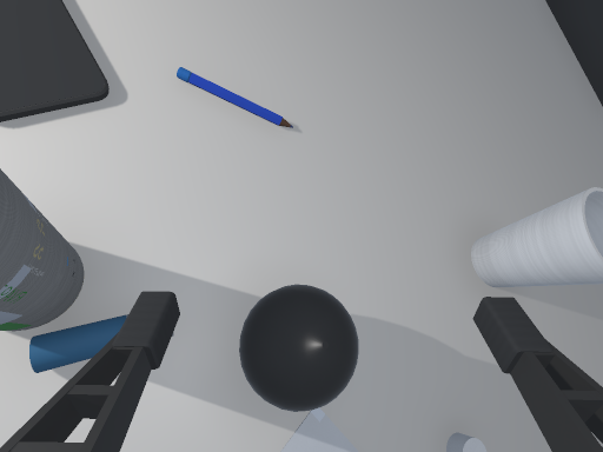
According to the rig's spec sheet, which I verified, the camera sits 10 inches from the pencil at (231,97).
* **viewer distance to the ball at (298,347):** 6 inches.
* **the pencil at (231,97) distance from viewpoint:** 10 inches.
